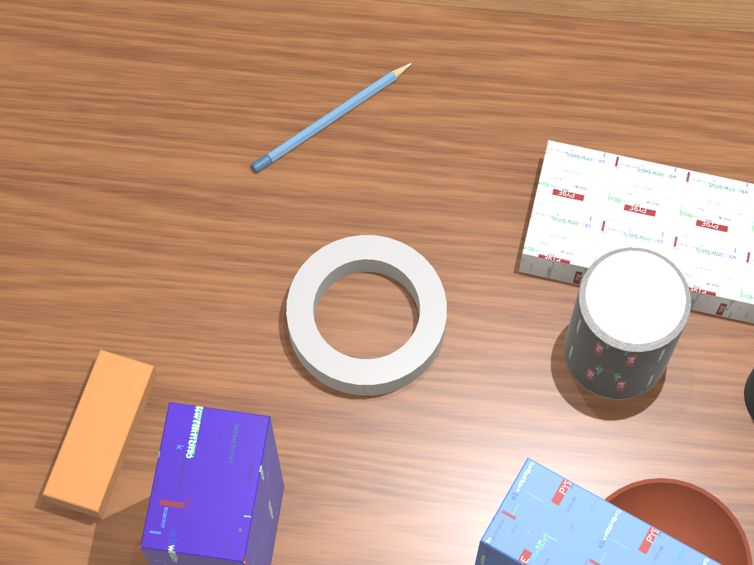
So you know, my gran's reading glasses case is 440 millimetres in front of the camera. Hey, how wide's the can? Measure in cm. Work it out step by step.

Distance from the camera ≈ 116.2 cm
Edges: (574, 306), (677, 340)
Apparent size = sqrt((677 - 574)^2 + (340 - 306)^2) = 108 px
Focal length ≈ 1770 px
True size = distance from the camera * apparent size / focal length = 116.2 * 108 / 1770 = 7.1 cm
